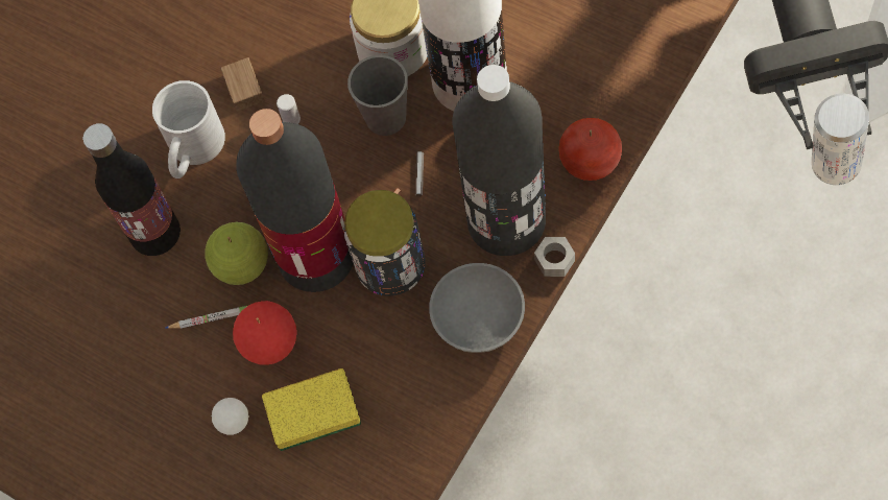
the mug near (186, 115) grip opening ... 0.07 meters
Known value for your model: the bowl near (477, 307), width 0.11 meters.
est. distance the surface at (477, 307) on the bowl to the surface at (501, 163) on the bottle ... 0.25 meters
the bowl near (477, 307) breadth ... 0.11 meters
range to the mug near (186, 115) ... 1.94 meters
